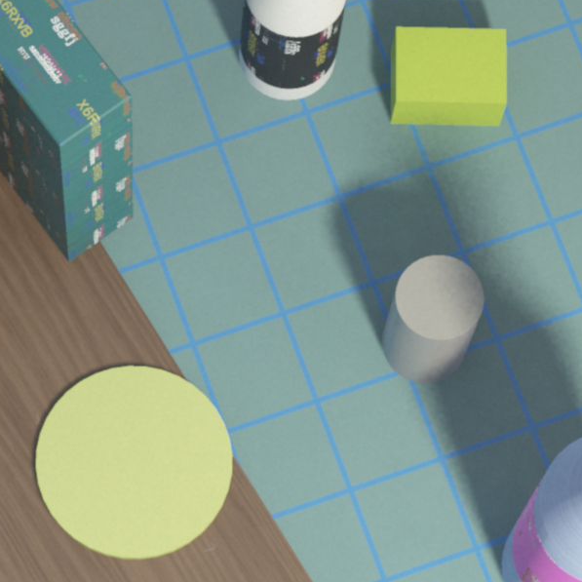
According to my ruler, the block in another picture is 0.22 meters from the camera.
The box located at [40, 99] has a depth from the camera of 1.25 meters.
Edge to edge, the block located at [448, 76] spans 0.05 meters.
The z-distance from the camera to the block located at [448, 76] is 1.4 meters.
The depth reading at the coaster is 1.38 meters.
